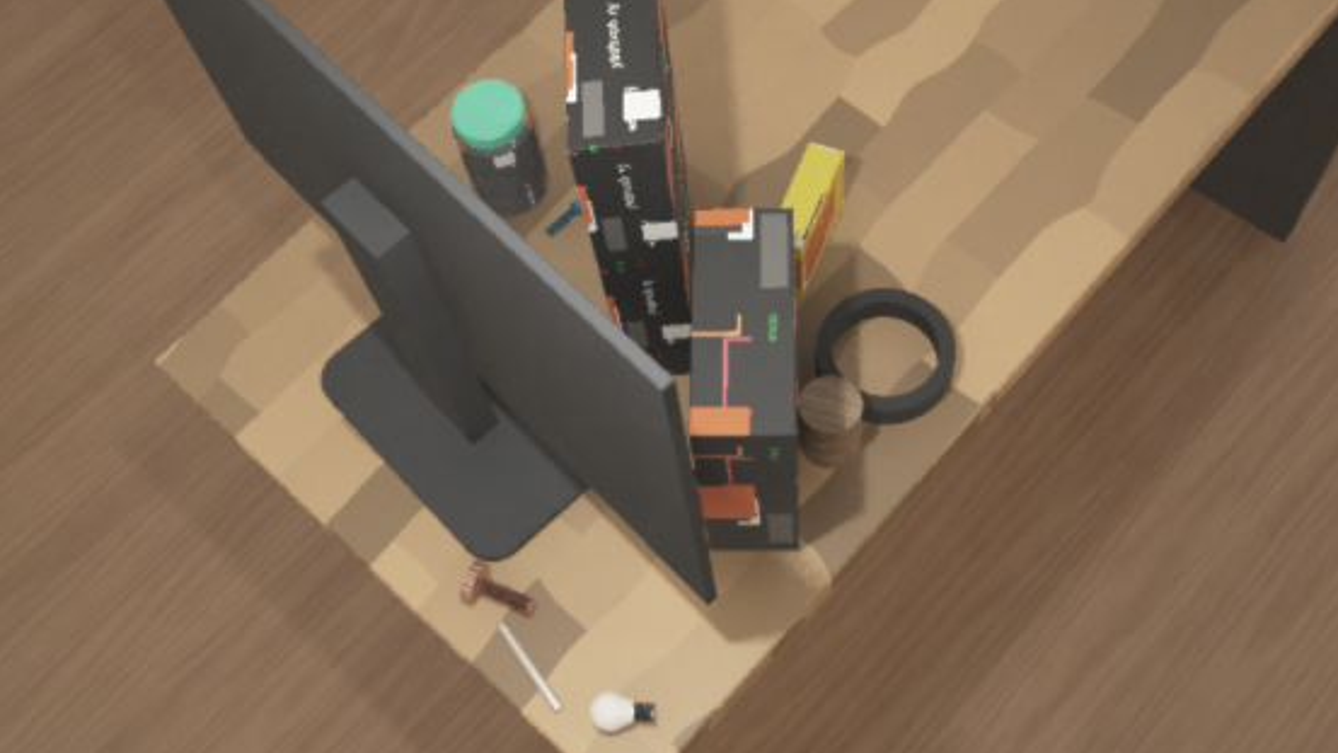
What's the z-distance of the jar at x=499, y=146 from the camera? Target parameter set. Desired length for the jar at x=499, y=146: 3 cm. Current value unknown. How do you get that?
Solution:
Actual size ≈ 11.0 cm
Opposite edges: (477, 82), (520, 211)
Size in the image = √((520 − 477)² + (211 − 82)²) = 136 px
Focal length ≈ 1480 px
Distance from the camera = focal length × actual size / size in the image = 1480 × 11.0 / 136 = 119.7 cm
